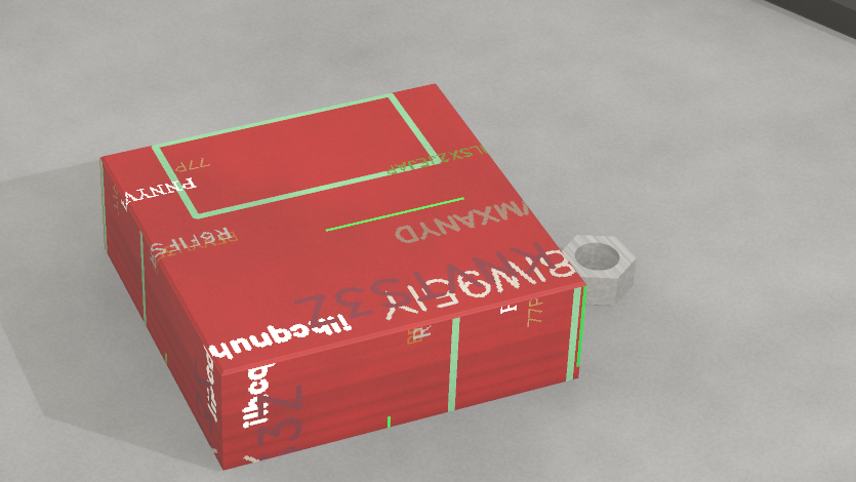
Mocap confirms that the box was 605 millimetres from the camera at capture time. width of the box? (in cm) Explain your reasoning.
Distance from the camera = 60.5 cm (from the question)
Endpoints: (142, 318), (535, 216)
Apparent size = sqrt((535 - 142)**2 + (318 - 216)**2) = 406 px
Focal length ~ 2640 px
True size = distance from the camera * apparent size / focal length = 60.5 * 406 / 2640 = 9.3 cm
